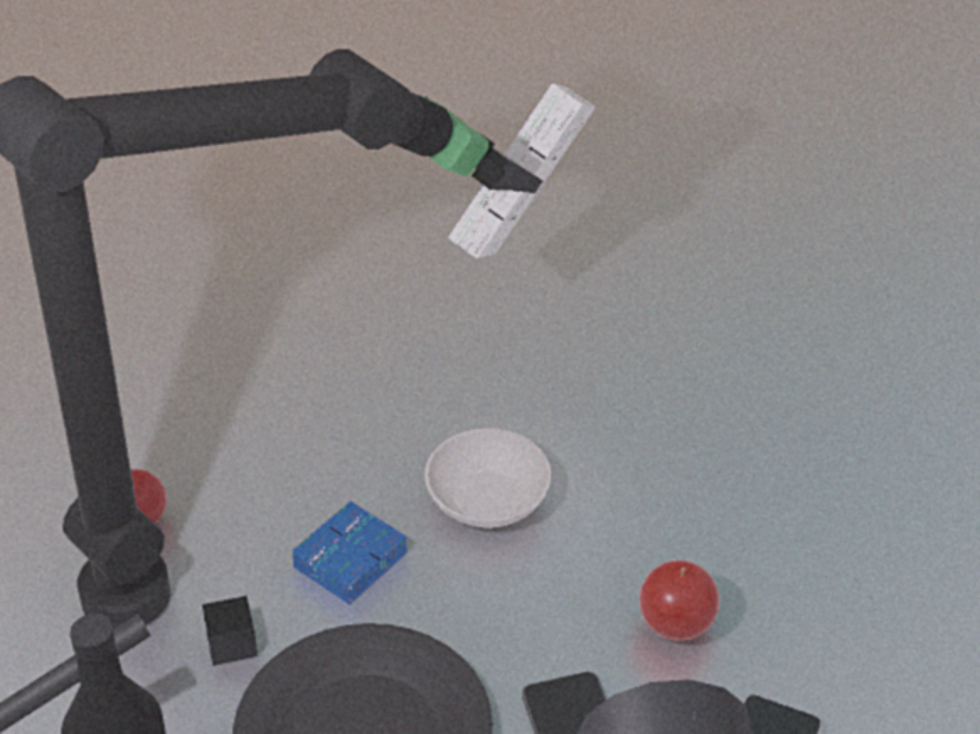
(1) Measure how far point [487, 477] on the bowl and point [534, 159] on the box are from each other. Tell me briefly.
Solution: approx 0.32 m
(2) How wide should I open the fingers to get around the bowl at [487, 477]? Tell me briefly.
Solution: Close to 0.12 m.
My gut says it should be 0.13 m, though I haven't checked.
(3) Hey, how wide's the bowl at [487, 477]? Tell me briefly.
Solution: Looks like 0.12 m.
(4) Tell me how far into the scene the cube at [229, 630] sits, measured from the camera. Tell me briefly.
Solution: Roughly 1.64 m.
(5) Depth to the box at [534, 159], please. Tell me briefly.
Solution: Depth: 1.77 m.
